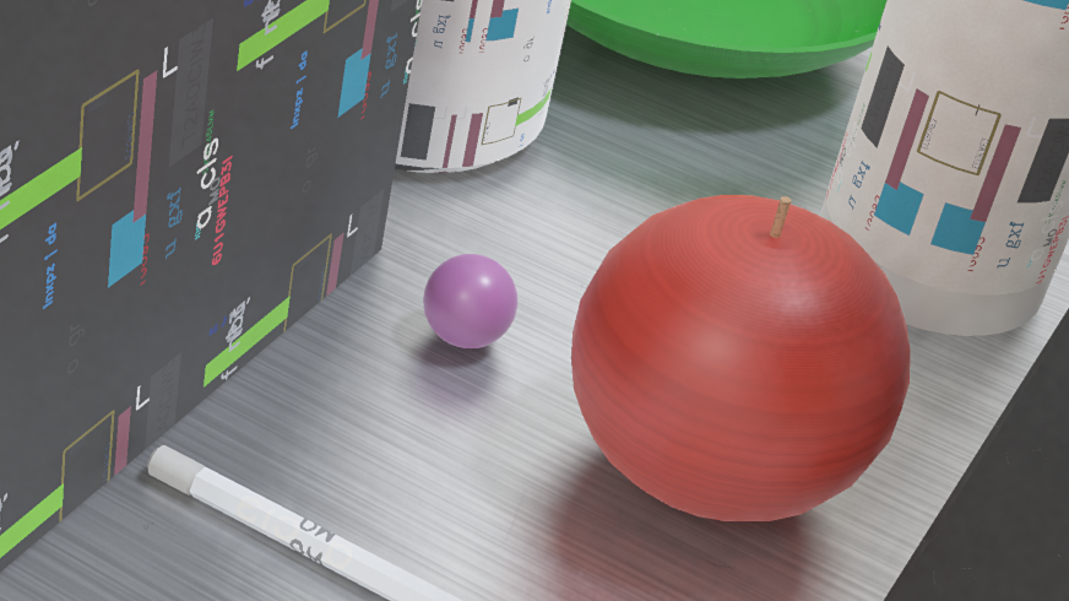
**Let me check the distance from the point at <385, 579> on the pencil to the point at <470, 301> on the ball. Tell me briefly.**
approx 9.5 cm

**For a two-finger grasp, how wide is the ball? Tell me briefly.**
I'd say 2.5 cm.

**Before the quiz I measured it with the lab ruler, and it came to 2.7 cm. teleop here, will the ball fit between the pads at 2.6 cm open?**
No.

